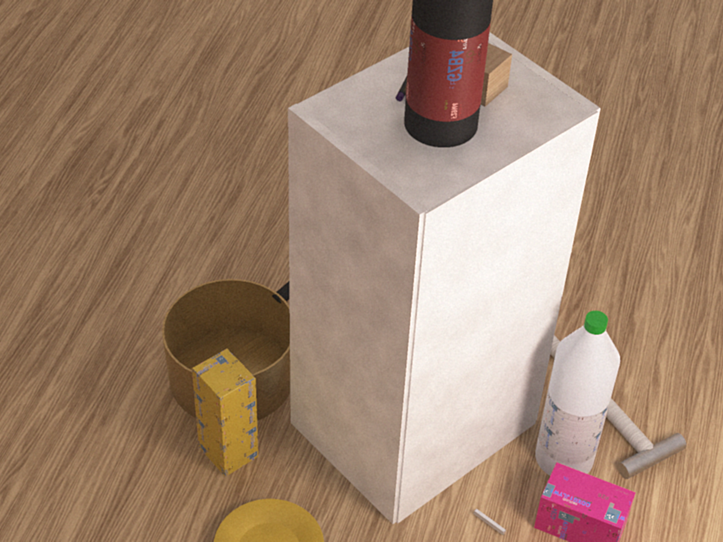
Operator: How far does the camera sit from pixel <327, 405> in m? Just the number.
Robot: 1.96
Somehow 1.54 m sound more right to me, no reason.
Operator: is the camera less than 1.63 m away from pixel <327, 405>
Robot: no
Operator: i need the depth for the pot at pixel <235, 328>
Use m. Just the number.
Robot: 2.22
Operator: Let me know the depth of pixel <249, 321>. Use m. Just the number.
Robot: 2.2
